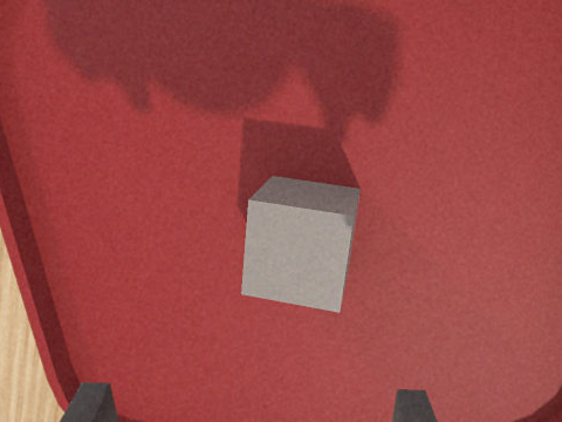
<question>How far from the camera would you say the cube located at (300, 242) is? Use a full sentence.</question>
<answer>The z-distance from the camera to the cube located at (300, 242) is 19cm.</answer>
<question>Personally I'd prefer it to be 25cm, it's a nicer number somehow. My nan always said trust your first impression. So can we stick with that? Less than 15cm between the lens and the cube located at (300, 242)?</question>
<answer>No.</answer>
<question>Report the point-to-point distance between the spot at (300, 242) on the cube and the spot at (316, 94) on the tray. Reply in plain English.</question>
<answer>Straight-line distance, the spot at (300, 242) on the cube to the spot at (316, 94) on the tray: 7cm.</answer>
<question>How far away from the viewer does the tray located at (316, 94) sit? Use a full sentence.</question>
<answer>Seen from the camera, the tray located at (316, 94) lies at a depth of 21cm.</answer>
